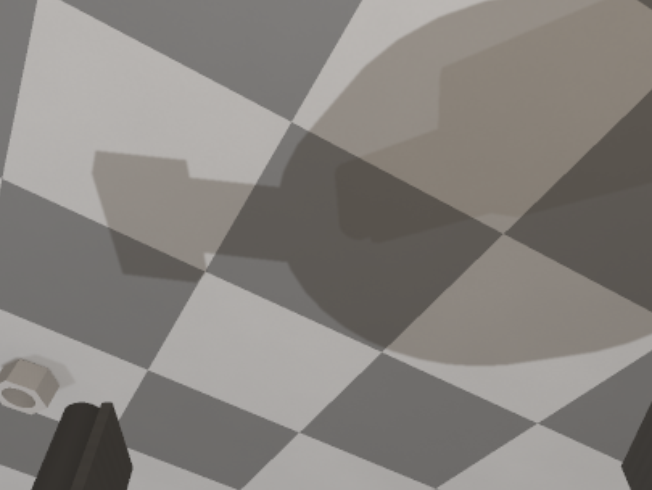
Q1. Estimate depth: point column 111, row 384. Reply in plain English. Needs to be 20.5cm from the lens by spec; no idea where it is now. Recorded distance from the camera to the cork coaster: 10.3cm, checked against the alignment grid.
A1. About 20.3cm.

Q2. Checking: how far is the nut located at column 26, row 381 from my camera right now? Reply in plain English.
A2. That's 19.7cm.

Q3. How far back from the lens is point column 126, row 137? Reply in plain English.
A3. About 13.4cm from the camera.

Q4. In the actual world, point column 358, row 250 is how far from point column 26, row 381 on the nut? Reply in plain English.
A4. It comes to 12cm.

